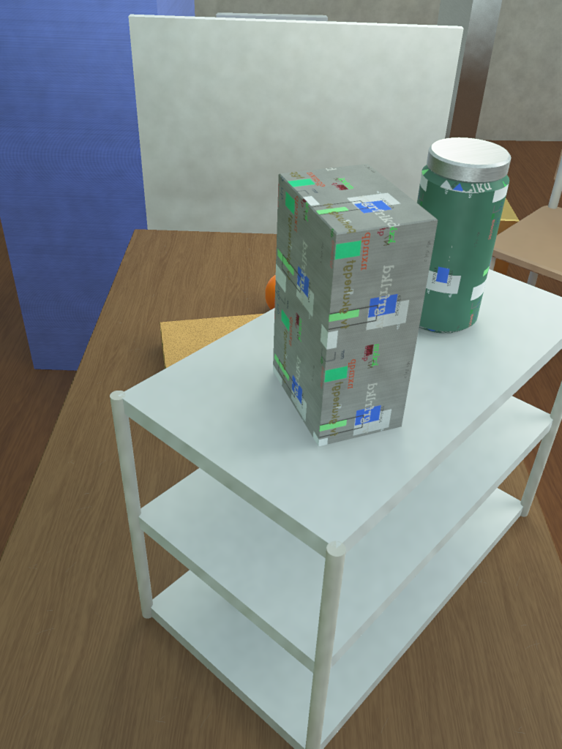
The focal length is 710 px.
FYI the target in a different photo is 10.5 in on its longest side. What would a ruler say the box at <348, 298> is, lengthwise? roughly 7.5 in
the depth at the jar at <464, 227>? roughly 22.1 in
